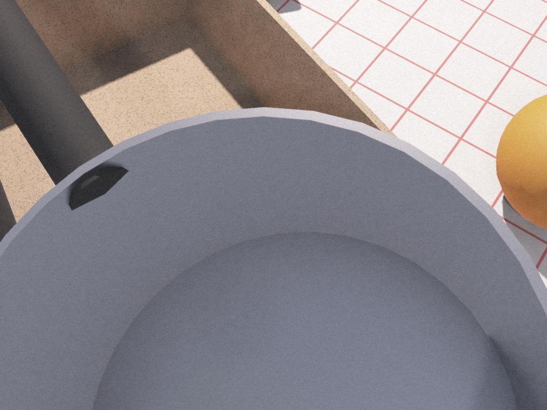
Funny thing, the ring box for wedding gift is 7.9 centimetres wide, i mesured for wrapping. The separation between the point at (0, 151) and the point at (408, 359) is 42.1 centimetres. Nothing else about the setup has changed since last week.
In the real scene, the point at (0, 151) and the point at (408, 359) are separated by 42.1 centimetres, point to point.
